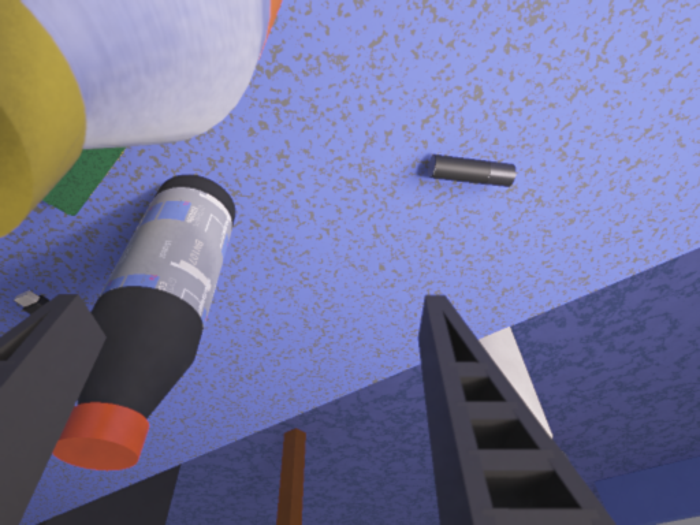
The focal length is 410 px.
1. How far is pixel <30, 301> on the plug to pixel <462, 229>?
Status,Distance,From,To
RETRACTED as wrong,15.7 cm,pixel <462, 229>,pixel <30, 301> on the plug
Going straight from pixel <30, 301> on the plug to pixel <462, 229> covers 32.7 cm.
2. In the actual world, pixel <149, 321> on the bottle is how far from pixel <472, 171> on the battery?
Taking depth into account, pixel <149, 321> on the bottle and pixel <472, 171> on the battery are 18.7 cm apart.
